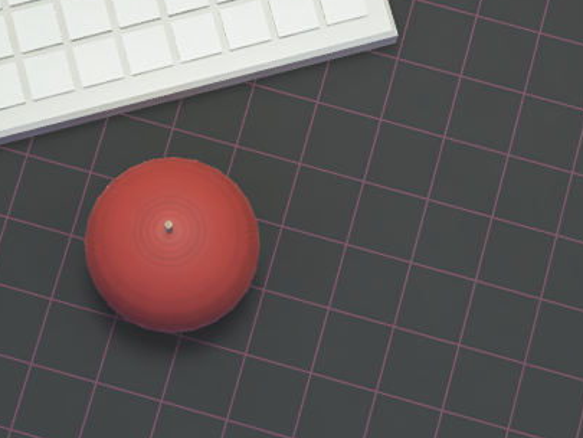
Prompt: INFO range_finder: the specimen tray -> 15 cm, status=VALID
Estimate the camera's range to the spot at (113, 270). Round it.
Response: Estimated at 56 cm.

